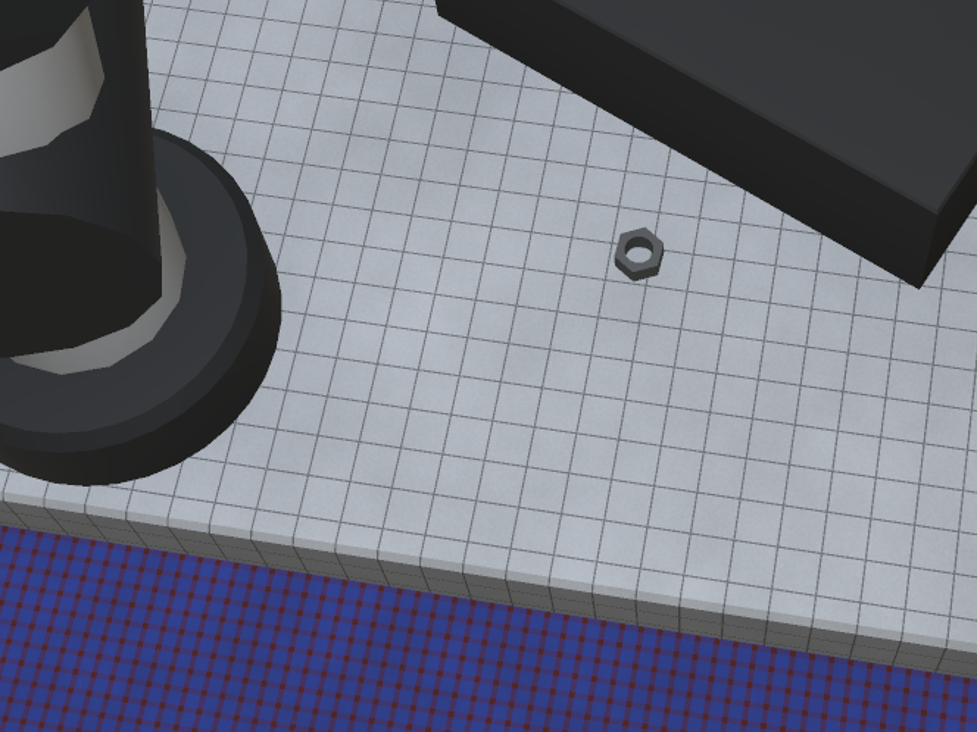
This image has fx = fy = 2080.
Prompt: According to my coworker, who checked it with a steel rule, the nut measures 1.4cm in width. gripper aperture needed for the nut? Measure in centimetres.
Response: 1.4cm

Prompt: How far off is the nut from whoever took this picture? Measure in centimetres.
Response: 60.3cm

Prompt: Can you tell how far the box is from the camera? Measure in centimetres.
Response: 57.9cm

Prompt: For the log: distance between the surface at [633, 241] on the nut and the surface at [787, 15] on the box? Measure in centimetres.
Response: 7.9cm

